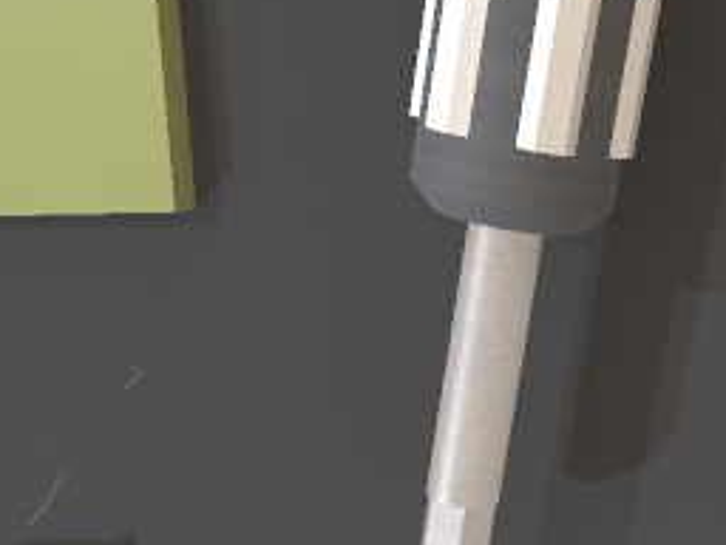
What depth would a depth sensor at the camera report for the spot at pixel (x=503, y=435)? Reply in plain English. Somewhere near 8 inches.
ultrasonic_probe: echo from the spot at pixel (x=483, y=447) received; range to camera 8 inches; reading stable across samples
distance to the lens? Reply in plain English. Depth: 8 inches.
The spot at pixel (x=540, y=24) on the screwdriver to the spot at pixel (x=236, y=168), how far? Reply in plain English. It comes to 2.5 inches.
